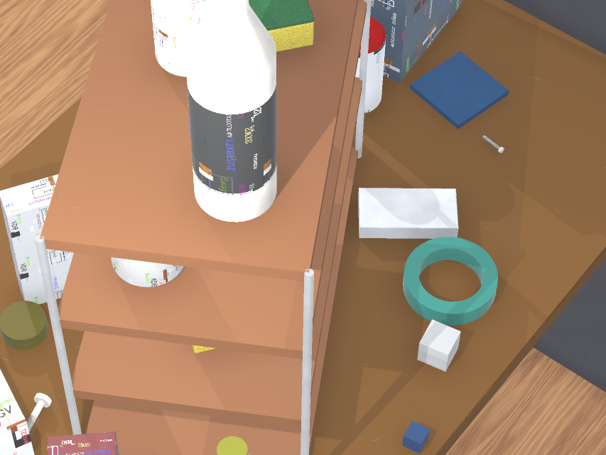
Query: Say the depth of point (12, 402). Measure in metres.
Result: 1.71
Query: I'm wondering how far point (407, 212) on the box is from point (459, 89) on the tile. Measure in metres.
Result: 0.22
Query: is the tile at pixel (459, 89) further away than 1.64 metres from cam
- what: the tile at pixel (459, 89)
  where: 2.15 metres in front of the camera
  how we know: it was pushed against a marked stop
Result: yep
